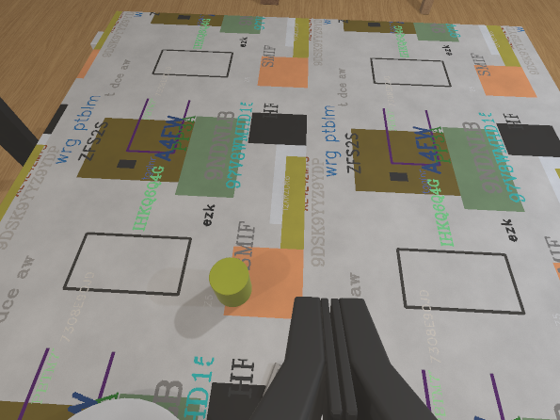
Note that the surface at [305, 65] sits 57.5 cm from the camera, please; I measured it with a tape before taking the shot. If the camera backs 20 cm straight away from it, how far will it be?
77.5 cm.
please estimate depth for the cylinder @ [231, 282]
Roughly 32.4 cm.
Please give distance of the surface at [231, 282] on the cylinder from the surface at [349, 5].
Roughly 258 cm.
